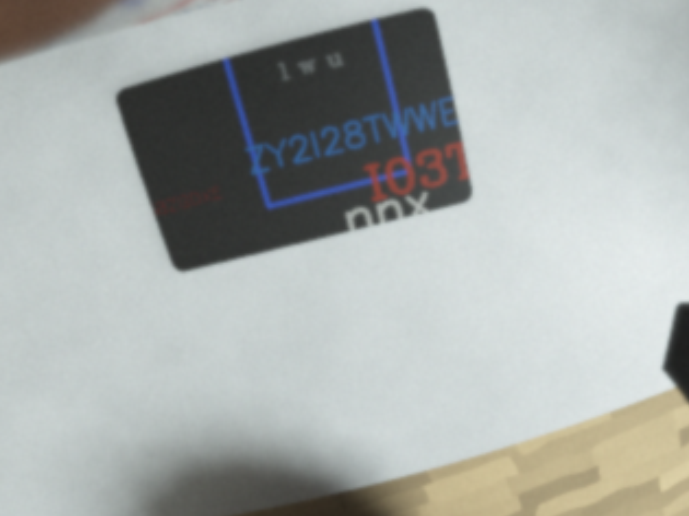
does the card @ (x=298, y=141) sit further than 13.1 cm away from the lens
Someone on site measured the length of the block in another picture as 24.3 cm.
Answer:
yes
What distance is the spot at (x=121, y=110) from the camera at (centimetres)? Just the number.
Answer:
16.6
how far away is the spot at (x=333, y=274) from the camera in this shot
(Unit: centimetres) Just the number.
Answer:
18.8
